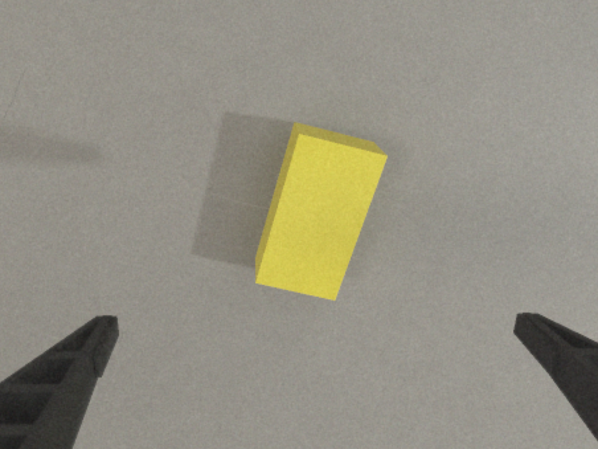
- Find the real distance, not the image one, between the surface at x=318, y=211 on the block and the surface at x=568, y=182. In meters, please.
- I'd say 0.117 m.
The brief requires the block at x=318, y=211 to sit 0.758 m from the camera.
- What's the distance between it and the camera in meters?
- Approximately 0.196 m.
